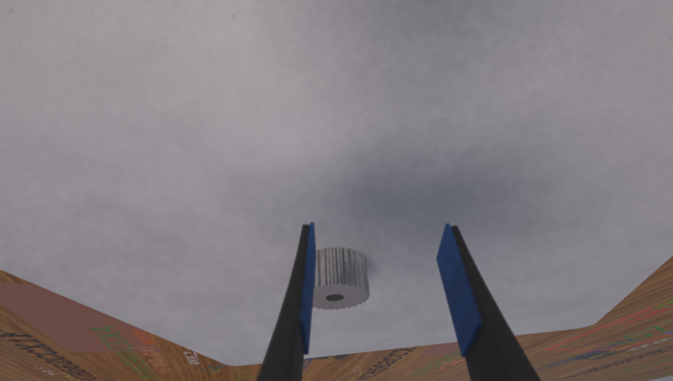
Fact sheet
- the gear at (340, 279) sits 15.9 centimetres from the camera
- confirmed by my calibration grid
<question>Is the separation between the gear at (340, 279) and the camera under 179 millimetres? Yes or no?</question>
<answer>yes</answer>
